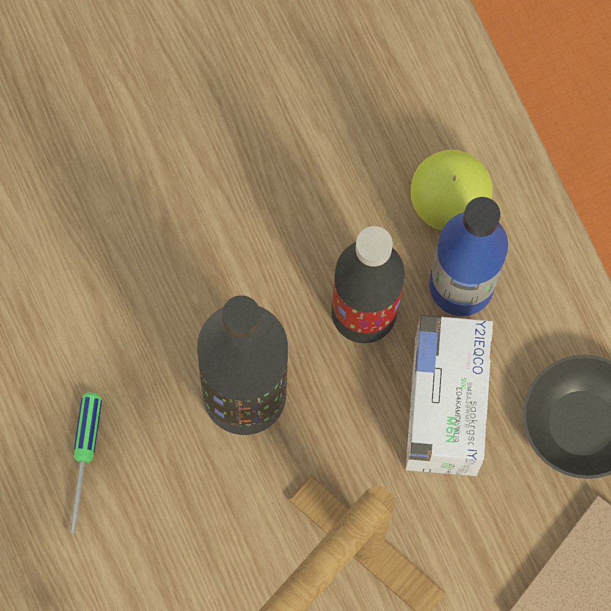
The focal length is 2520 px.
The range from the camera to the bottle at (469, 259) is 2.15 metres.
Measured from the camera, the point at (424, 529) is 2.26 metres away.
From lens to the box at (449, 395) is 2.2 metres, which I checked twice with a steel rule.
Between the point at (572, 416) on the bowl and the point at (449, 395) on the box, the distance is 0.14 metres.
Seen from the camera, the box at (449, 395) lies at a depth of 2.2 metres.
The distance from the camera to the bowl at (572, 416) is 2.27 metres.
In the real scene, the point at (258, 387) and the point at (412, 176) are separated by 0.33 metres, point to point.
